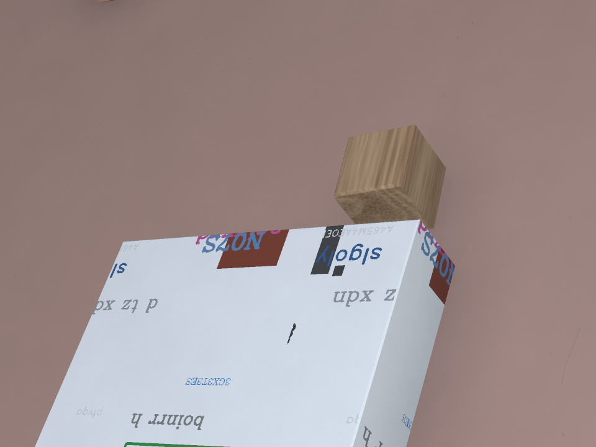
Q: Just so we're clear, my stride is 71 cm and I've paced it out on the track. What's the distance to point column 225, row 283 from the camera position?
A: About 61.2 cm.
